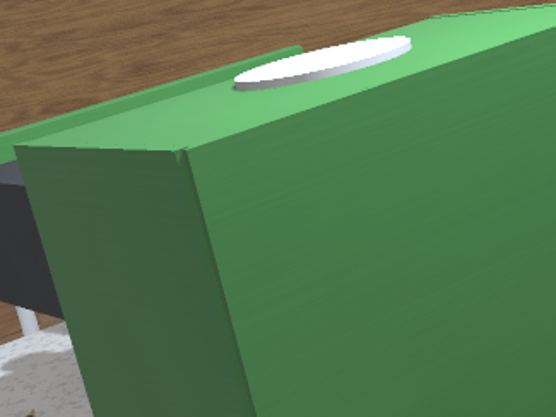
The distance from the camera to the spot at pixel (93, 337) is 0.62 m.
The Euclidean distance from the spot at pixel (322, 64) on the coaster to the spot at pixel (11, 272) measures 0.22 m.
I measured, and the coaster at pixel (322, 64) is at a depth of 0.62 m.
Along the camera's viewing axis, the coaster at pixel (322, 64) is 0.62 m out.
